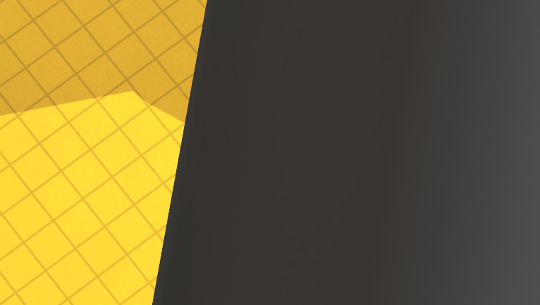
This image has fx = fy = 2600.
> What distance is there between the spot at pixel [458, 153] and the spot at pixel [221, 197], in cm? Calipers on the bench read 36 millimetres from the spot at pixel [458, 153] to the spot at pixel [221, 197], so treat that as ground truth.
3.6 centimeters
